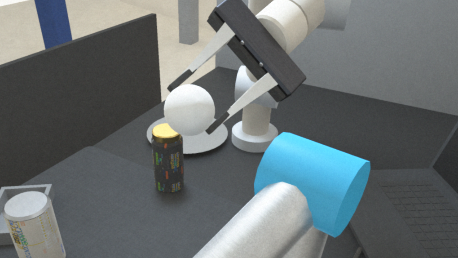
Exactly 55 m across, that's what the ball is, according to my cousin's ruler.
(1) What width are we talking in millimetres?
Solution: It looks closer to 55 mm, so I'd double-check that 55 m.
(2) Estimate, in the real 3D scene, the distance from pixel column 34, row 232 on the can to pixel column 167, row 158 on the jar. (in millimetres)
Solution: 268 mm
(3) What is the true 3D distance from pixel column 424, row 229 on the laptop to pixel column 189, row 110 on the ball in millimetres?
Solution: 518 mm
